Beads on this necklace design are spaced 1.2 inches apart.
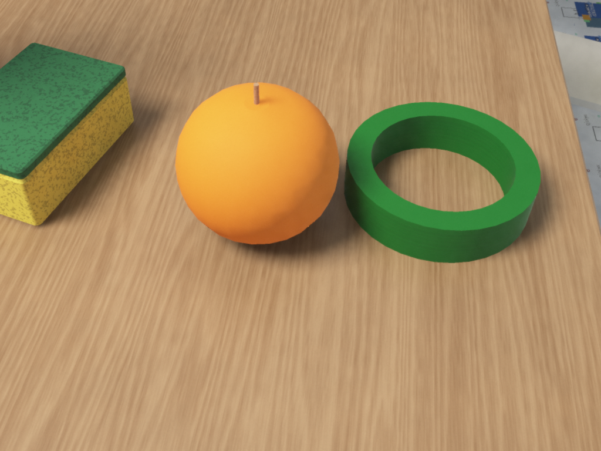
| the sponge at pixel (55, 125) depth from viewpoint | 14.4 inches |
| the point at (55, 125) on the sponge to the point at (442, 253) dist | 8.1 inches |
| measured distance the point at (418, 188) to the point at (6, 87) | 9.1 inches |
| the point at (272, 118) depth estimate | 12.6 inches |
